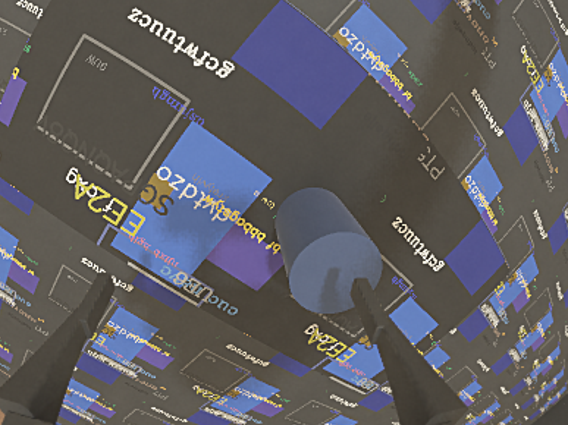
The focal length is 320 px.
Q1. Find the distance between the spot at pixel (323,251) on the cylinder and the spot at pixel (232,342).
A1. 165 millimetres.

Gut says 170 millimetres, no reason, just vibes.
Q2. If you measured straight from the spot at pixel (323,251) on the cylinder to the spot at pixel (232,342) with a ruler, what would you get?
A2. 165 millimetres.

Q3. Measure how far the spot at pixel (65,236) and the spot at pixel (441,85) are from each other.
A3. 316 millimetres.

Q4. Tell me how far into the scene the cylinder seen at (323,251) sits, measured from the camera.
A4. 167 millimetres.

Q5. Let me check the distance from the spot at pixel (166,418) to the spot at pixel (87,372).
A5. 120 millimetres.

